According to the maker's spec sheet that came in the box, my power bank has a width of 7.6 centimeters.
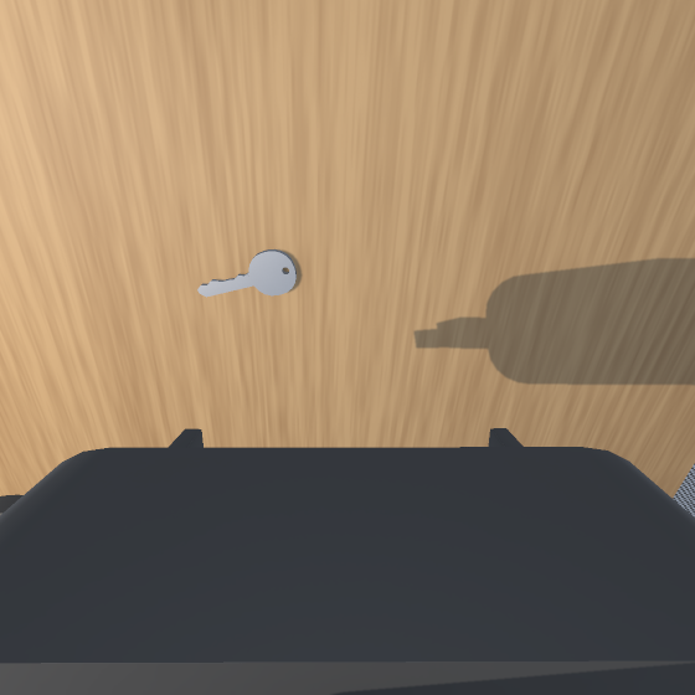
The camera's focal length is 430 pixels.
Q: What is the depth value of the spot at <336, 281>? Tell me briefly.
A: Its depth is about 24 centimeters.
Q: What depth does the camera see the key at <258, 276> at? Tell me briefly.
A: That's 23.5 centimeters.
